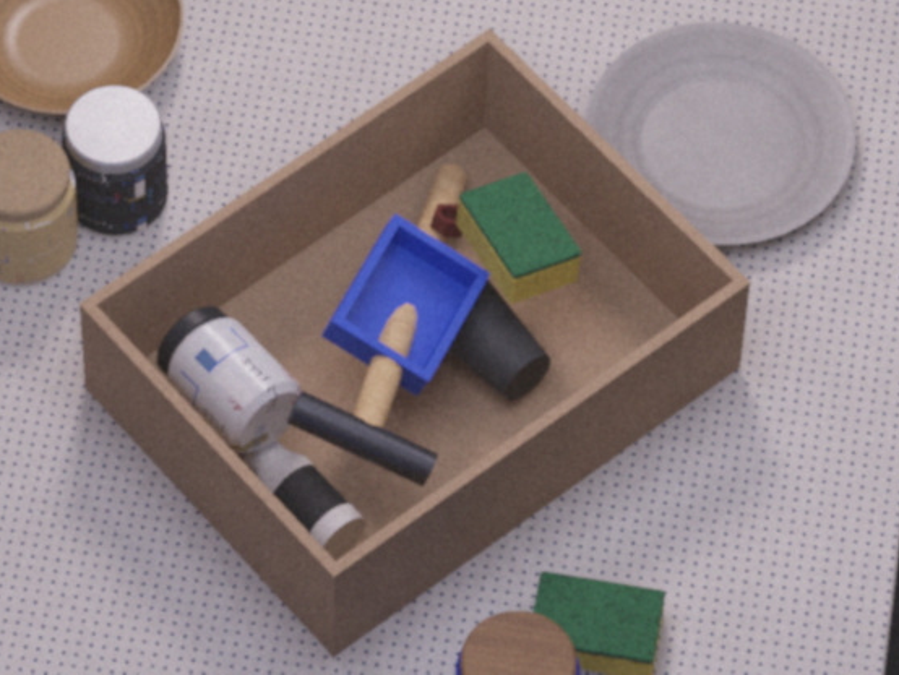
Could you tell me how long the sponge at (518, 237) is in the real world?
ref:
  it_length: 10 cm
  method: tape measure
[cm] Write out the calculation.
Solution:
Physical span ≈ 10.0 cm (as stated)
No estimate is needed, so the answer is 10.0 cm.
